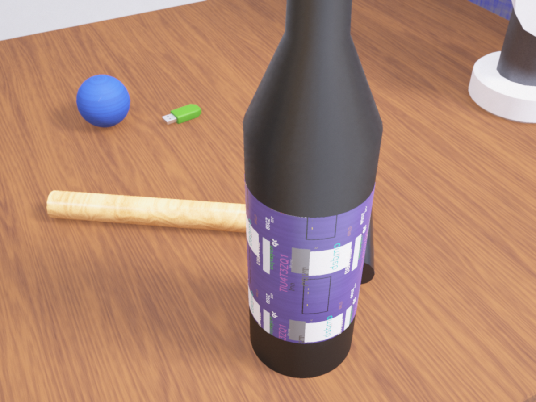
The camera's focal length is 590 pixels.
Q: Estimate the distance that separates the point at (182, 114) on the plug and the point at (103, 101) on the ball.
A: 3.5 inches
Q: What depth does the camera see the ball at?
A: 24.3 inches
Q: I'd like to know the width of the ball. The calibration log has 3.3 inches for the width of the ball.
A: 3.3 inches
